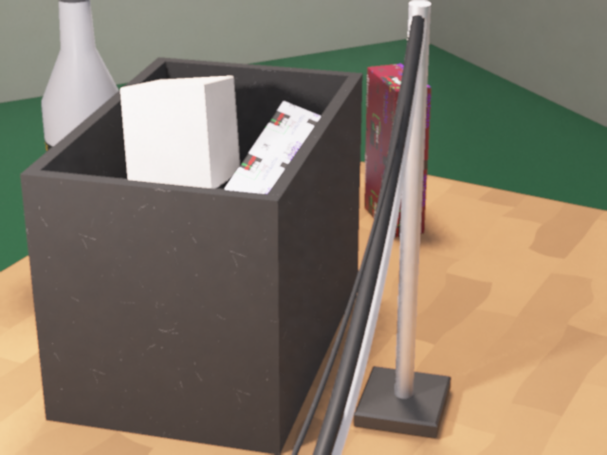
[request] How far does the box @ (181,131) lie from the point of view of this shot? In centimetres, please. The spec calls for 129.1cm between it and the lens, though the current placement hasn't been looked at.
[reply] 99.8
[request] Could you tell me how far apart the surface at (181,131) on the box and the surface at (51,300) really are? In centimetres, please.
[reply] 16.8
